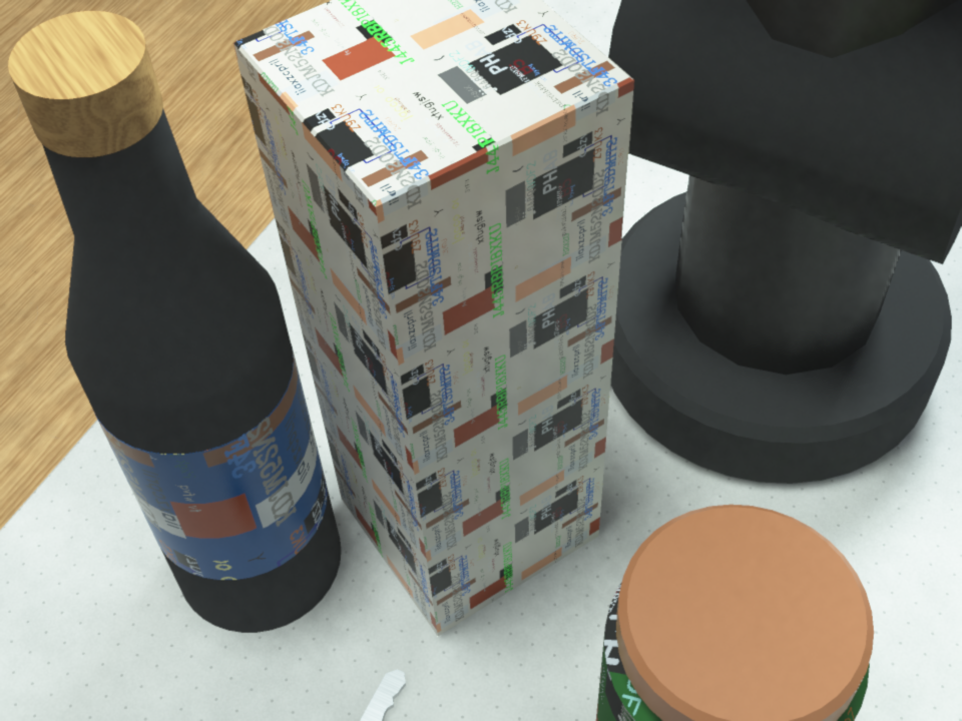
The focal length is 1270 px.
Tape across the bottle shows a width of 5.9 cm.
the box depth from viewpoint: 30.9 cm
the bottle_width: 5.9 cm
